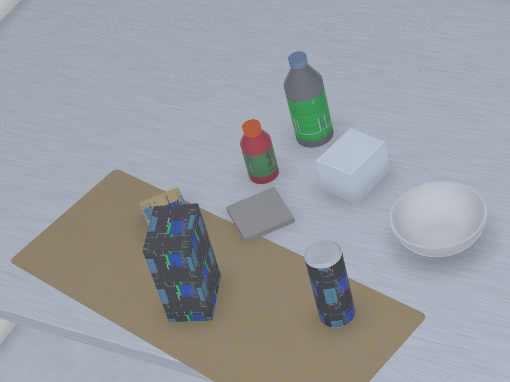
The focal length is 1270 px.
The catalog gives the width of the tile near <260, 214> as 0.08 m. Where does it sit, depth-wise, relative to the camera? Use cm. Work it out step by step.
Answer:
Actual size = 8.0 cm, as given
Endpoints: (235, 225), (285, 203)
Size in pixels = √((285 - 235)² + (225 - 203)²) = 55 px
Distance = focal length · actual size / size in pixels = 1270 · 8.0 / 55 = 184.7 cm
